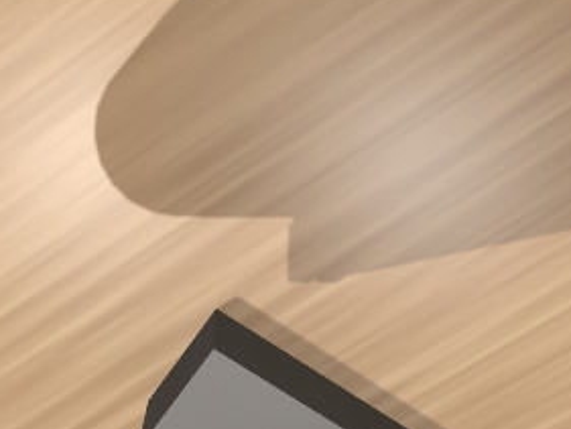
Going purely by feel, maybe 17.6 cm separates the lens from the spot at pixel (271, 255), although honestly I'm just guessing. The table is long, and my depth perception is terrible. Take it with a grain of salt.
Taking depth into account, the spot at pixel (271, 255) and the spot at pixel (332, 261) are 1.5 cm apart.
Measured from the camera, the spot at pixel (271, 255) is 17.1 cm away.
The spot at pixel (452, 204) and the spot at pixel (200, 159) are 6 cm apart.
